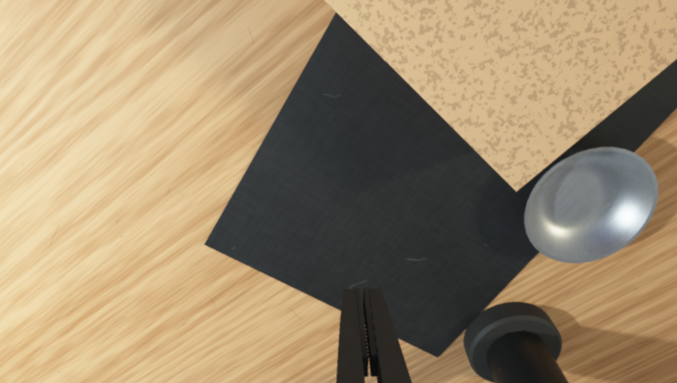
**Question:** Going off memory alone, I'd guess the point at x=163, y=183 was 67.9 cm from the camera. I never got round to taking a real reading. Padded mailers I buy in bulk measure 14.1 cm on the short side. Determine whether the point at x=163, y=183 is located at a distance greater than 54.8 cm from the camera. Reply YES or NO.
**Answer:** NO

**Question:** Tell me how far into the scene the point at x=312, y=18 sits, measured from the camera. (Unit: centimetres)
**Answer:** 30.8 cm

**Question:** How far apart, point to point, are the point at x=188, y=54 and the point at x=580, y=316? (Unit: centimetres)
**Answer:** 43 cm

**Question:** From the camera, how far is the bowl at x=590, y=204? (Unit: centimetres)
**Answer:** 36.6 cm

